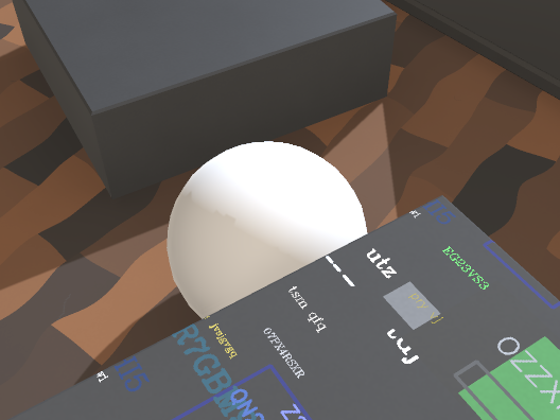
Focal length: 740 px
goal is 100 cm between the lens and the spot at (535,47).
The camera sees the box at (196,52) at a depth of 25 cm.
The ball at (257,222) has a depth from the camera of 18 cm.
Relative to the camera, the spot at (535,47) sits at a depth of 31 cm.
